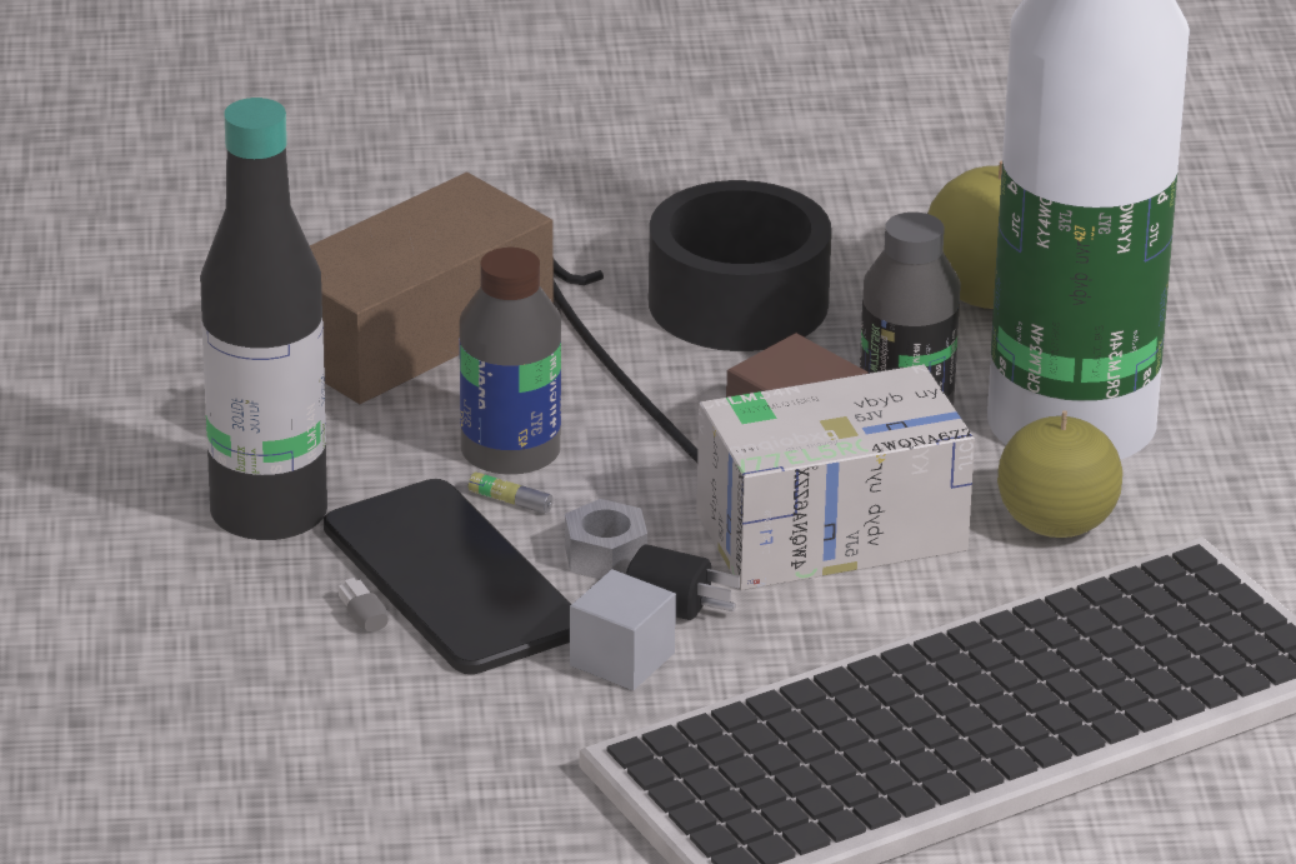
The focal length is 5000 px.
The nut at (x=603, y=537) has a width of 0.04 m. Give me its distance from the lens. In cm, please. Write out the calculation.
Actual size ≈ 4.0 cm (your figure)
Endpoints: (565, 538), (646, 538)
Size in the image = 646 - 565 = 81 px
Depth = focal length · actual size / size in the image = 5000 · 4.0 / 81 = 246.9 cm
